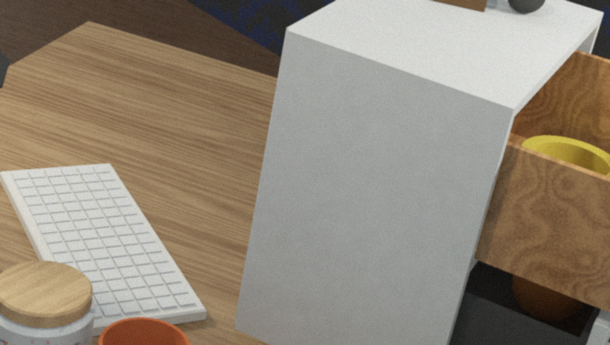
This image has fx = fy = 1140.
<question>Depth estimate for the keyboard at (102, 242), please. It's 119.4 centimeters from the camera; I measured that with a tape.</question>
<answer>119.4 centimeters.</answer>
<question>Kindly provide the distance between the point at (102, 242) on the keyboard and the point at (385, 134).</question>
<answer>37.3 centimeters.</answer>
